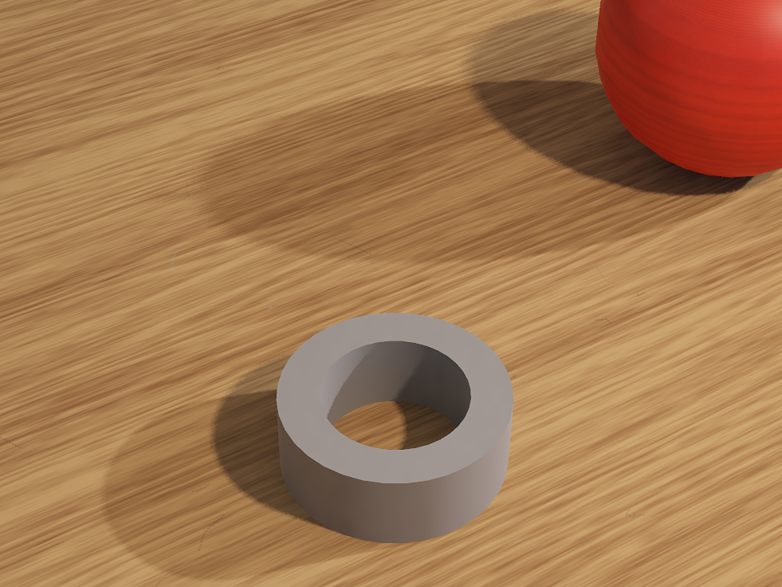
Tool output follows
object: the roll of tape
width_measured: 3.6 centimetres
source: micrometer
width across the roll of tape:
3.6 centimetres
